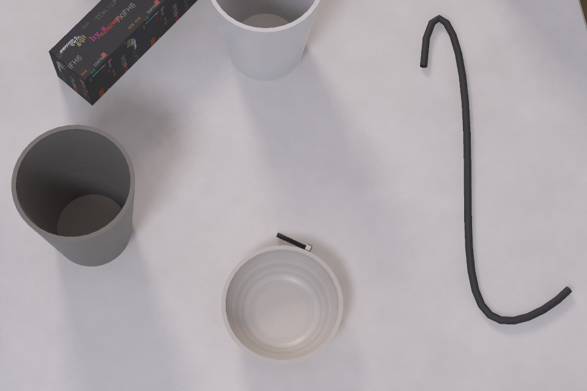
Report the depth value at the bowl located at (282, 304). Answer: about 96.5 cm
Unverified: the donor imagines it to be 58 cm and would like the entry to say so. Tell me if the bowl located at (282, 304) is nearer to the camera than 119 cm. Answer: yes
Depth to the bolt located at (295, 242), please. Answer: about 98 cm
